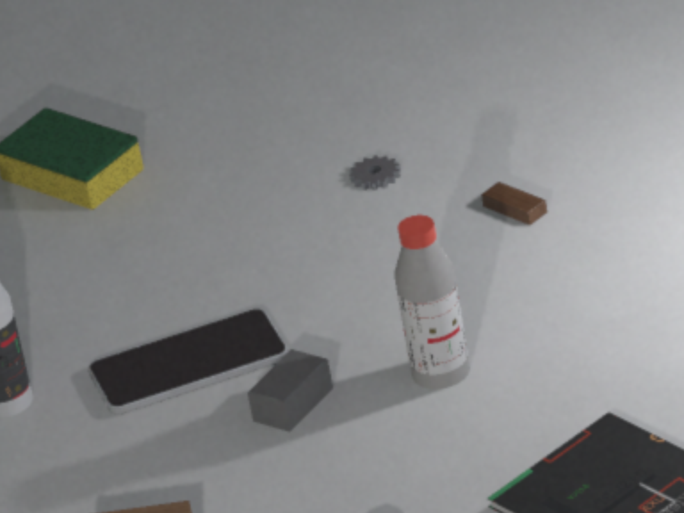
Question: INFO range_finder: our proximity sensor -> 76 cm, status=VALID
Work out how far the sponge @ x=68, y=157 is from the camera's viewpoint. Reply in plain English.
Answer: It's about 419 cm away.

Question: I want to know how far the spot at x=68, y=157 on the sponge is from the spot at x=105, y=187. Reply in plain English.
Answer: That's roughly 4 cm.

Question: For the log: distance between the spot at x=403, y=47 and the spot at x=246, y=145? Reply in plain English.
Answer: That's roughly 19 cm.

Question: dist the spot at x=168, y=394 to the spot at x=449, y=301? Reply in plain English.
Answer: I'd say 26 cm.

